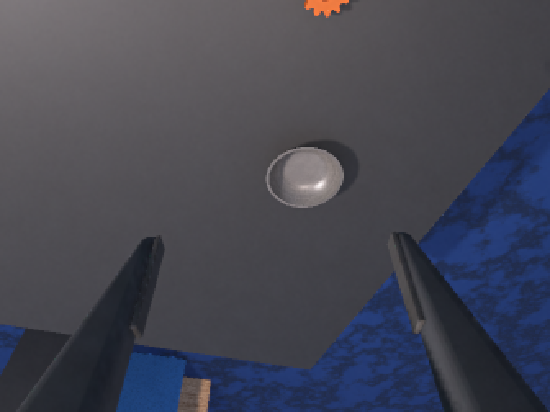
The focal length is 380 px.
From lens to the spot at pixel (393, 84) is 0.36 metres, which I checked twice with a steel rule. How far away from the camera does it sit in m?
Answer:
The range from the camera to the spot at pixel (393, 84) is 0.36 metres.
